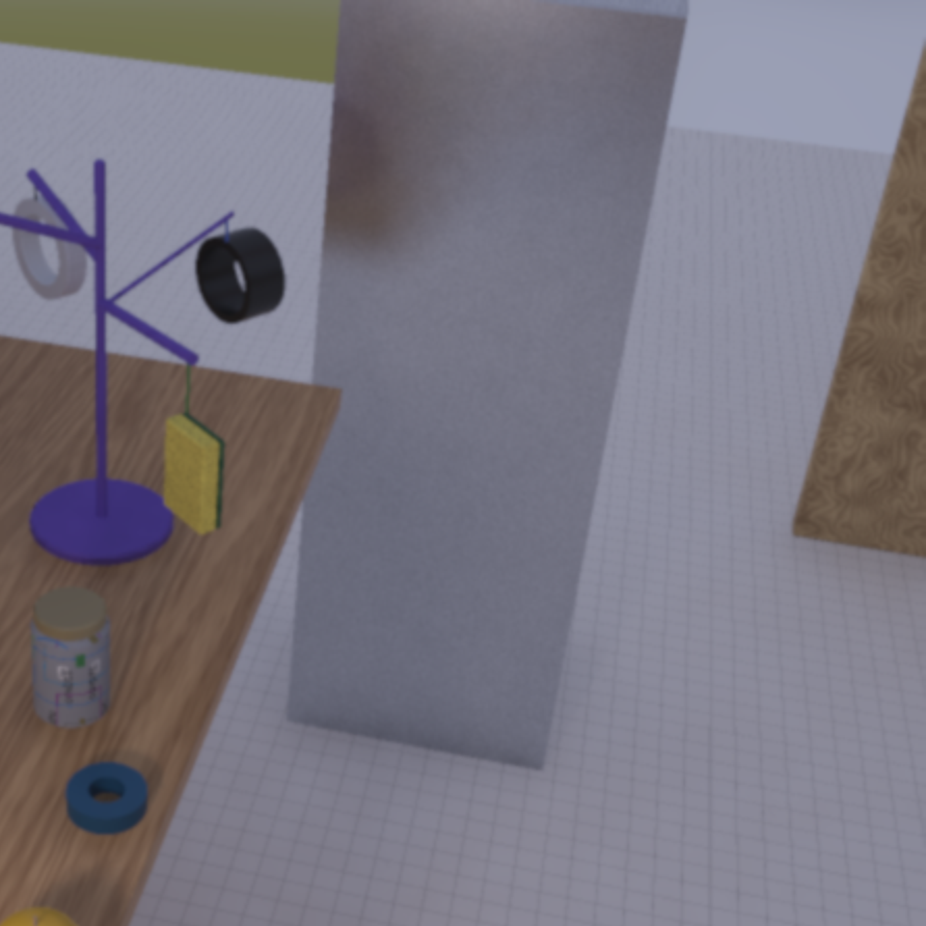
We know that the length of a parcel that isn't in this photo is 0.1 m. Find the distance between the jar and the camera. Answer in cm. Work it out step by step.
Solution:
Real span ≈ 12.9 cm
Edges: (70, 588), (70, 727)
Span in the image = 727 - 588 = 139 px
Focal length ≈ 1590 px
Distance from the camera = focal length × real span / span in the image = 1590 × 12.9 / 139 = 147.6 cm
